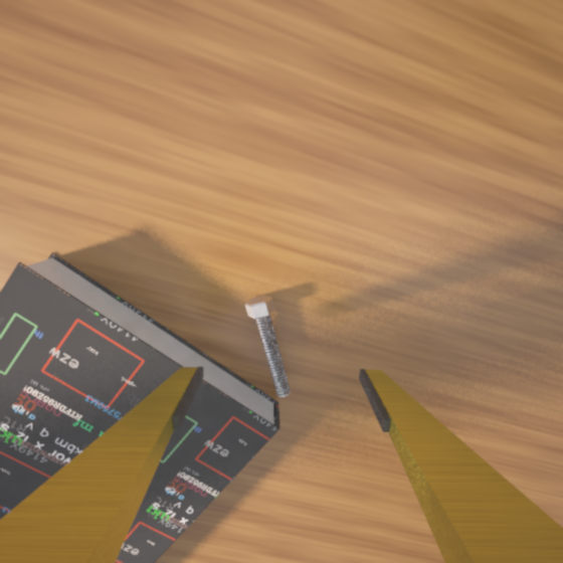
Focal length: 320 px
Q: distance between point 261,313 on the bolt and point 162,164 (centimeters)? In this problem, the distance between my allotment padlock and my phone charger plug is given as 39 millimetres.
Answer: About 8.4 cm apart.
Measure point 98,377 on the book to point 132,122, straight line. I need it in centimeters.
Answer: ~11.9 cm
